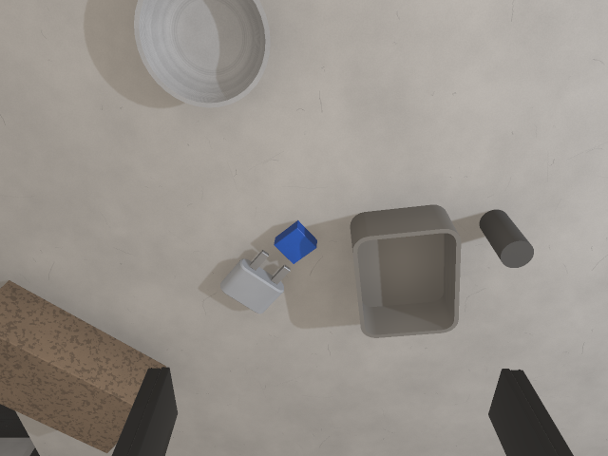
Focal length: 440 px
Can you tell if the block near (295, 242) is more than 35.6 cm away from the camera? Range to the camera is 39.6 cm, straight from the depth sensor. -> yes
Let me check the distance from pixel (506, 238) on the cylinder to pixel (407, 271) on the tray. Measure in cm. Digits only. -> 10.1
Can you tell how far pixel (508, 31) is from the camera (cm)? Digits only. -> 31.9
